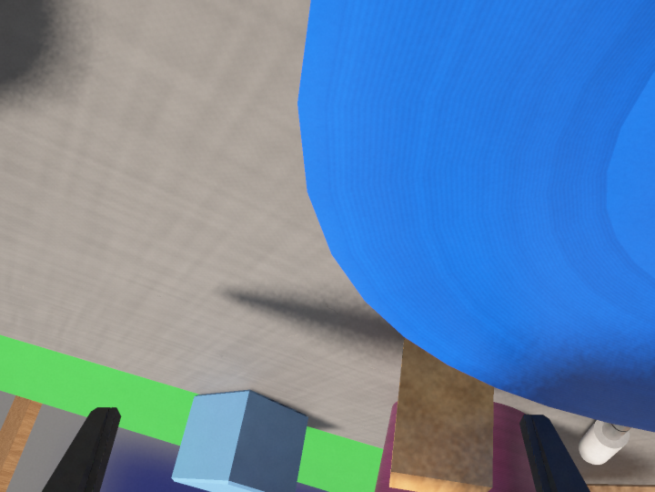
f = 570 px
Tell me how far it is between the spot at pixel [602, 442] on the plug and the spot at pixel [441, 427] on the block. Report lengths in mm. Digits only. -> 80
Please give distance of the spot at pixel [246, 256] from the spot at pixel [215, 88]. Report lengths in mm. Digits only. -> 55
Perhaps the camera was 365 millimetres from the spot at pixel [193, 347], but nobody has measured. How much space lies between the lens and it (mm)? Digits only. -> 206
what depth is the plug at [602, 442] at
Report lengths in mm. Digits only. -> 192
